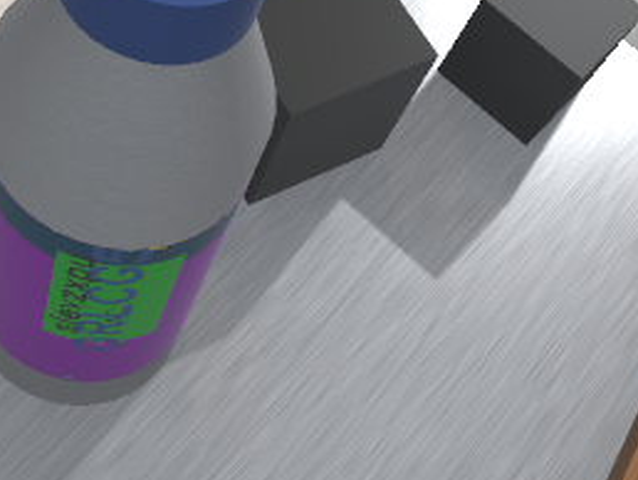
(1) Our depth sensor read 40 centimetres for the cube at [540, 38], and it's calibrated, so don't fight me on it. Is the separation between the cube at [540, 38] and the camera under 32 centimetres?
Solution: No.
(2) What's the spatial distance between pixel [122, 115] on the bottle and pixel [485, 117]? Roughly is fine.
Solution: 22 centimetres.
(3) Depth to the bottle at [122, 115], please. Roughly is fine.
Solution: 23 centimetres.
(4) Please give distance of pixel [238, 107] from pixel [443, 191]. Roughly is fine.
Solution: 18 centimetres.
